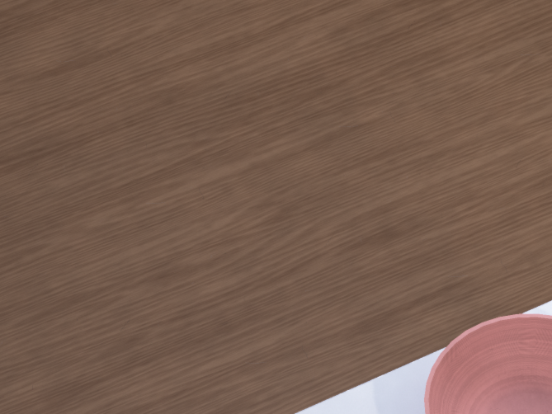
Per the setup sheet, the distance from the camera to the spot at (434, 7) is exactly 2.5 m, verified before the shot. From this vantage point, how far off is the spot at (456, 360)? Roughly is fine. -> It's 1.4 m away.
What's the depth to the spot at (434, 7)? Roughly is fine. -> No need to estimate: it's 2.5 m.
